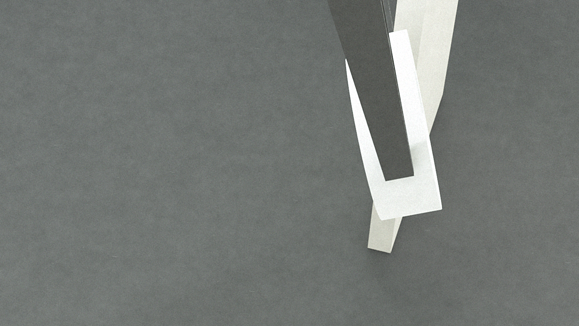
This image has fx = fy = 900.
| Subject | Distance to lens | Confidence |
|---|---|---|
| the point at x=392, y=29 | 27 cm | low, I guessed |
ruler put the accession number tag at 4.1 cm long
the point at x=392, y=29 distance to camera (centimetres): 30.1
